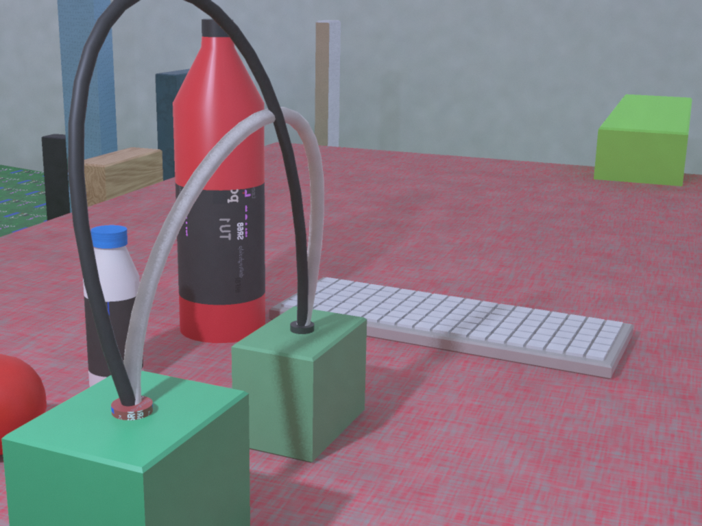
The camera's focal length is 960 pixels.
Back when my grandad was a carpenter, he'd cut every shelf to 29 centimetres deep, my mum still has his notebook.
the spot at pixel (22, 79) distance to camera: 539.6 centimetres
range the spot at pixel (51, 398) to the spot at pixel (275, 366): 23.3 centimetres
